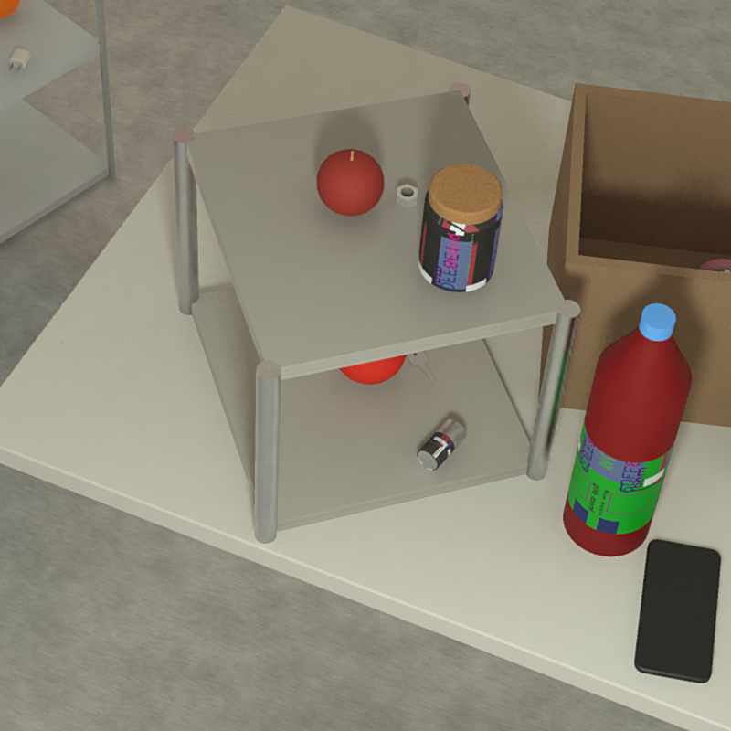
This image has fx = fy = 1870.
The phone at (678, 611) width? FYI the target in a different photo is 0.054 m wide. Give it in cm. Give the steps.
Distance from the camera ~ 181.0 cm
Opposite edges: (641, 607), (715, 615)
Size in pixels = sqrt((715 - 641)**2 + (615 - 607)**2) = 74 px
Actual size = distance from the camera * size in pixels / focal length = 181.0 * 74 / 1870 = 7.2 cm
